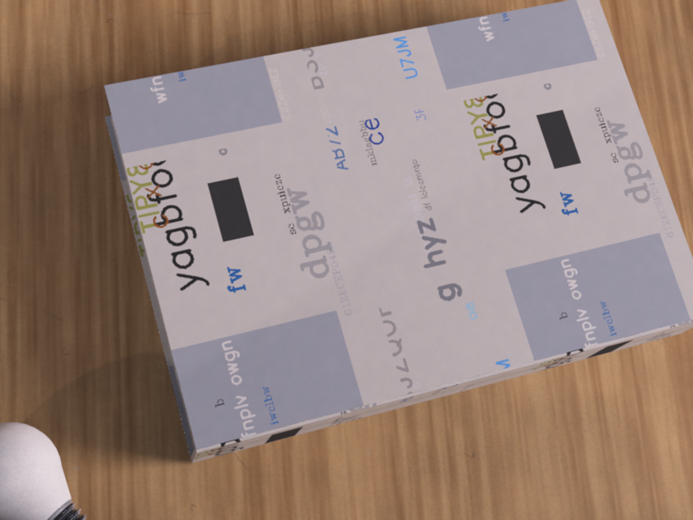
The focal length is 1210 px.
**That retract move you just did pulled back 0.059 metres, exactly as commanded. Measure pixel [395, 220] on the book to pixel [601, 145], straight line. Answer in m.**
0.09 metres

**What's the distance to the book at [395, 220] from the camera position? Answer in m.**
0.445 metres

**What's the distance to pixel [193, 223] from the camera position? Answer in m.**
0.43 metres

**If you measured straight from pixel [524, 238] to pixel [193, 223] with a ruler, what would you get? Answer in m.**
0.123 metres

